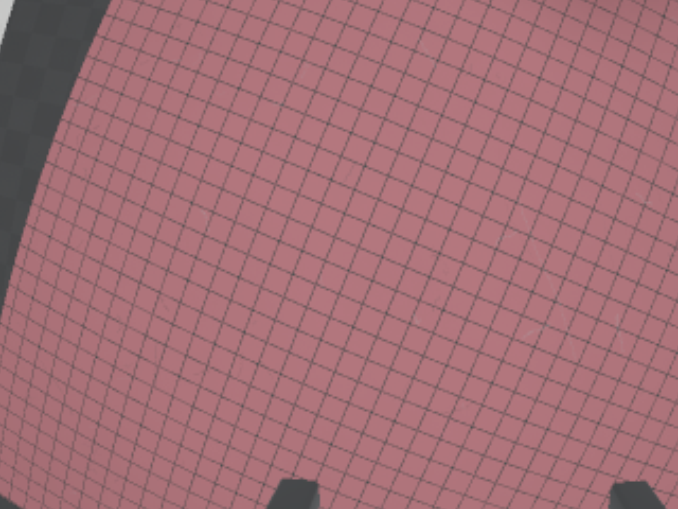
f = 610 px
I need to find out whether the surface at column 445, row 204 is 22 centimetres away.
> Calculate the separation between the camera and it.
20.5 centimetres
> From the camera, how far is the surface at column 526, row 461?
20.8 centimetres
